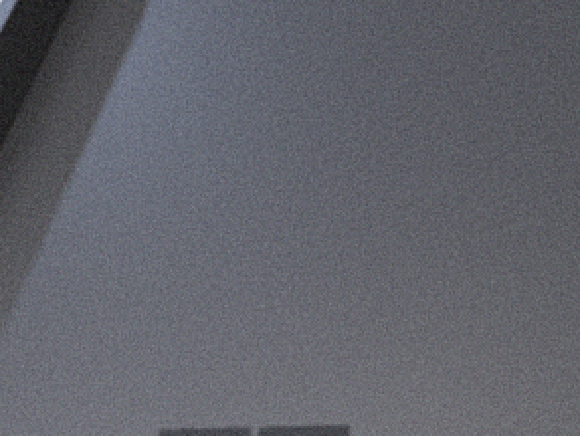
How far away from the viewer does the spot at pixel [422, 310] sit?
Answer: approx. 15.7 centimeters
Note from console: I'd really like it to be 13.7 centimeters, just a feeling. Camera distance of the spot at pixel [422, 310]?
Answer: approx. 15.7 centimeters
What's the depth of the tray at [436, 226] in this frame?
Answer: approx. 16.3 centimeters
